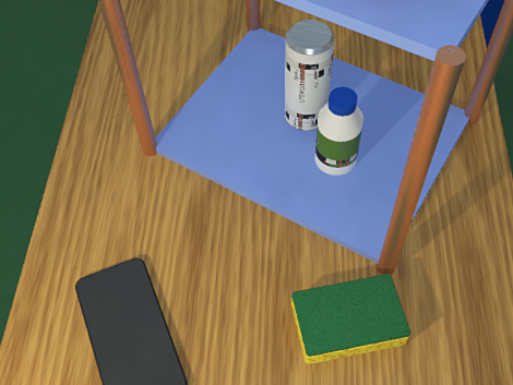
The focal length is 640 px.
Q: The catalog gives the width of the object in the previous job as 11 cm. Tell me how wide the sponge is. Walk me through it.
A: Distance ≈ 63.3 cm
Opposite edges: (343, 283), (358, 353)
Size in pixels = √((358 - 343)² + (353 - 283)²) = 72 px
Real size = distance · size in pixels / focal length = 63.3 · 72 / 640 = 7.1 cm
